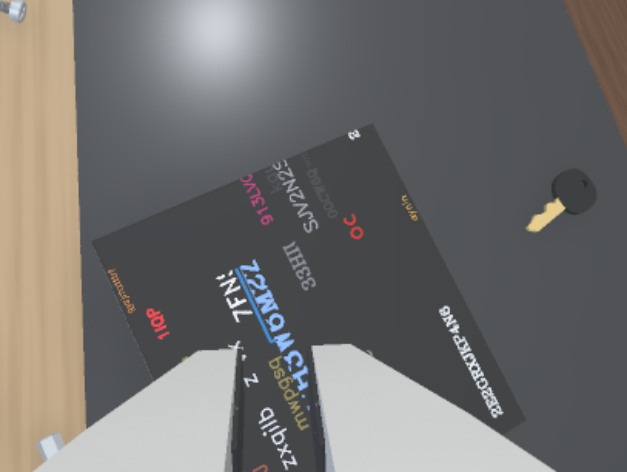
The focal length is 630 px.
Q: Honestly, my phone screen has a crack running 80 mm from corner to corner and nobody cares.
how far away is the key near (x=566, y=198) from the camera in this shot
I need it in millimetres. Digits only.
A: 316
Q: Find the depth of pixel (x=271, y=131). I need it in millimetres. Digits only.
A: 287
